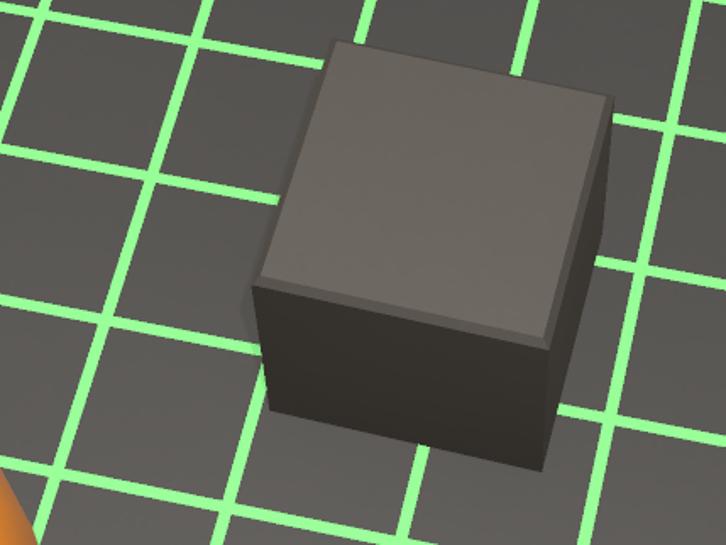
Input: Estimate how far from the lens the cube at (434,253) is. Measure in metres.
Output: 0.273
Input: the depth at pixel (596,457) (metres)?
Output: 0.296
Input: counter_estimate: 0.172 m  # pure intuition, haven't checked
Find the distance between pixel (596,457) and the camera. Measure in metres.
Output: 0.296
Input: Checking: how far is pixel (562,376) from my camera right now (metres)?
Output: 0.294
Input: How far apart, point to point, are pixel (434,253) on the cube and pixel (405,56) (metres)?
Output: 0.025
